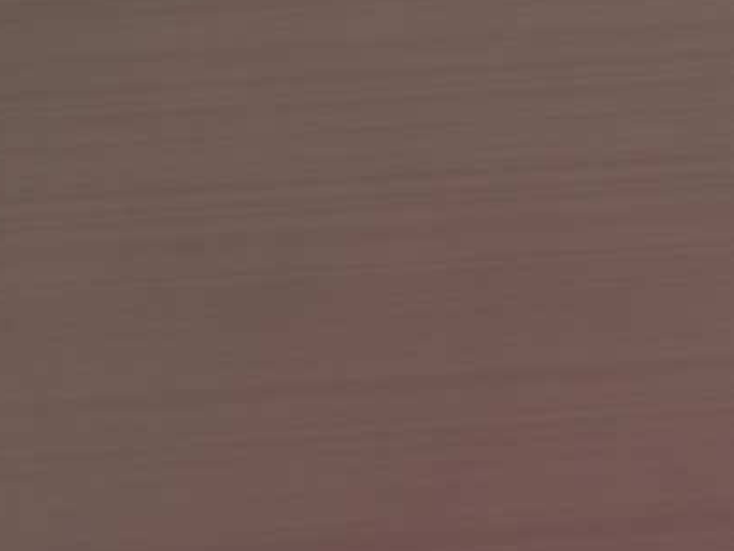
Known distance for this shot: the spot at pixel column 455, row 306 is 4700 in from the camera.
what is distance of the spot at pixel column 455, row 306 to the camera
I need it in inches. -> That 4700 in doesn't fit this picture. I'd estimate 24.5 in.
